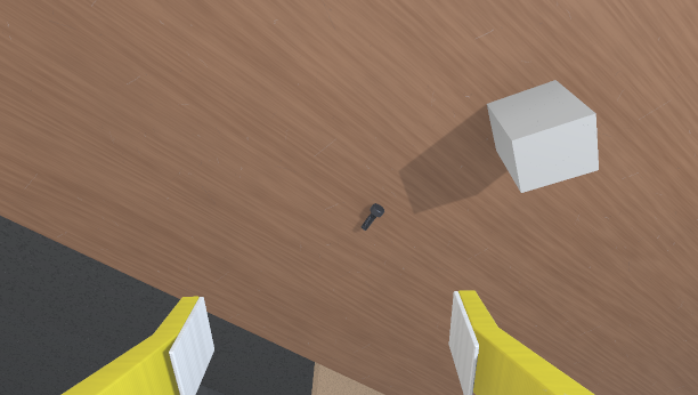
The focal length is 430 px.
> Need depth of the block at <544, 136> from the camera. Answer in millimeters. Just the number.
253
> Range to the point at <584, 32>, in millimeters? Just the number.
280
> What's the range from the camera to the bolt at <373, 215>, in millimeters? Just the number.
350
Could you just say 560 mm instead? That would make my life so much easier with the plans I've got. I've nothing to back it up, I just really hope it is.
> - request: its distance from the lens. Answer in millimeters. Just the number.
350
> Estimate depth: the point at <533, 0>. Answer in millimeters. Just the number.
272
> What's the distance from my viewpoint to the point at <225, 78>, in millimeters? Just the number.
301
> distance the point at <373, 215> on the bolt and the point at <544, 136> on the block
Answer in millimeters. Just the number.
145
